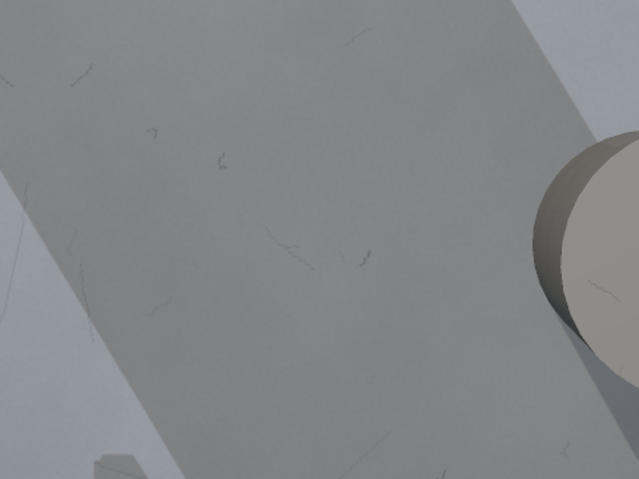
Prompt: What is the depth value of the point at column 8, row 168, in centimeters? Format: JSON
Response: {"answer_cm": 17.4}

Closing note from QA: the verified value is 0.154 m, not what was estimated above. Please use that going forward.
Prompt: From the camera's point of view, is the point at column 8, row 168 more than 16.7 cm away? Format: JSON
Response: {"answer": false}

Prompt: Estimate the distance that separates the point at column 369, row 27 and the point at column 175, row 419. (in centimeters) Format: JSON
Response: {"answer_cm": 7.7}

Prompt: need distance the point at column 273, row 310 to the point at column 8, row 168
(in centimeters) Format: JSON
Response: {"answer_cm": 5.4}

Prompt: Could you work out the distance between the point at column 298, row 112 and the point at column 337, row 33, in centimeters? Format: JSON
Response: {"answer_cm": 1.5}

